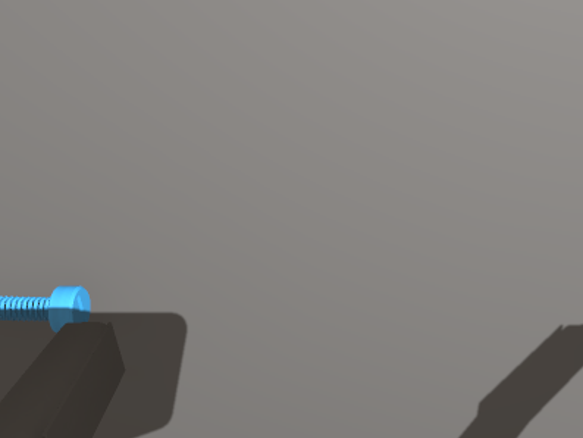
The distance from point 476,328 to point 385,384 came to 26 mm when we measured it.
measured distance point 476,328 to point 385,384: 26 mm
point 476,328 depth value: 124 mm
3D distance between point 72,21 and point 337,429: 105 mm
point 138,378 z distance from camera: 138 mm
